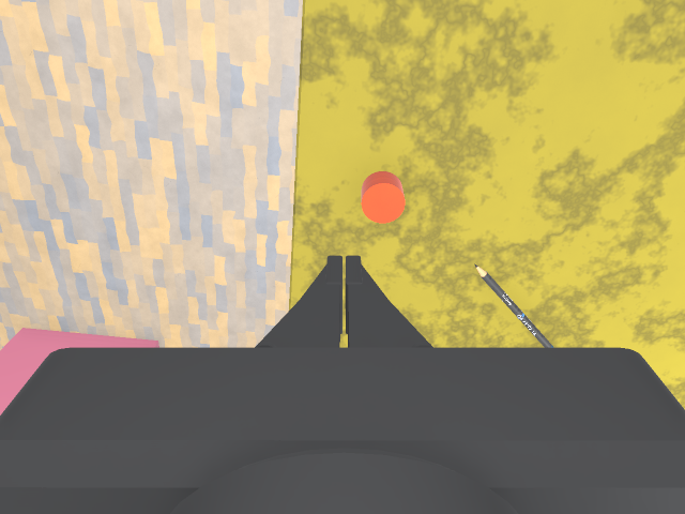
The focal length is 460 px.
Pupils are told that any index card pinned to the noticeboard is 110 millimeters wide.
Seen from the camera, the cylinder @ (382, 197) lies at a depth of 360 millimeters.
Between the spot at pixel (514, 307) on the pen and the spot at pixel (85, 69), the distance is 1193 millimeters.
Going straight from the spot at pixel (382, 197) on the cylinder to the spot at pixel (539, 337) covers 222 millimeters.
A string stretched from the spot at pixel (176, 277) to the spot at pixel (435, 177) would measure 1250 millimeters.
